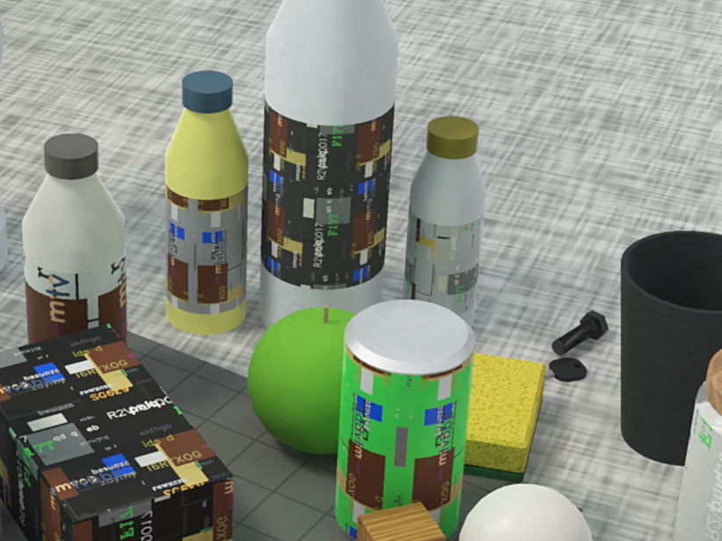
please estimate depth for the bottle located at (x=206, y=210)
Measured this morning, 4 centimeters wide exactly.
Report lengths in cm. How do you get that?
Real span = 4.0 cm, as given
Edges: (165, 202), (247, 202)
Apparent span = 247 − 165 = 82 px
Focal length ≈ 2030 px
Distance = focal length × real span / apparent span = 2030 × 4.0 / 82 = 99.0 cm
